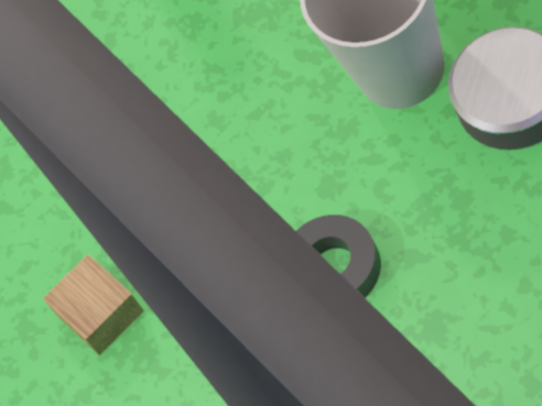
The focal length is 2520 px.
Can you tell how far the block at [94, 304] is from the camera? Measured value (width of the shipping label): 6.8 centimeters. I'd estimate 176.5 centimeters.
